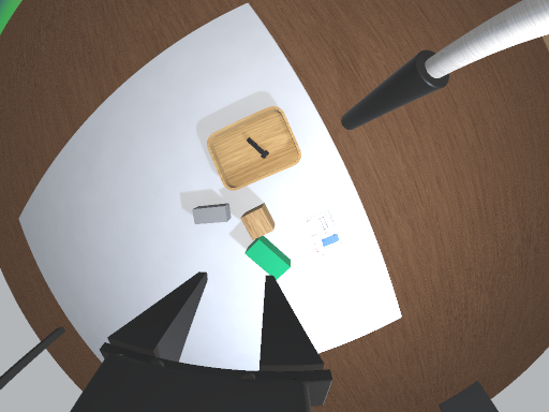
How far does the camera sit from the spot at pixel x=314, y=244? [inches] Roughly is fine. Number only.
18
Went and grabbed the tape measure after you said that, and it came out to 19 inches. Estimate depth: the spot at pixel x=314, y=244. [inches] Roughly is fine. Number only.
19
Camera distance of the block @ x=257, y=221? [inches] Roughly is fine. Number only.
17
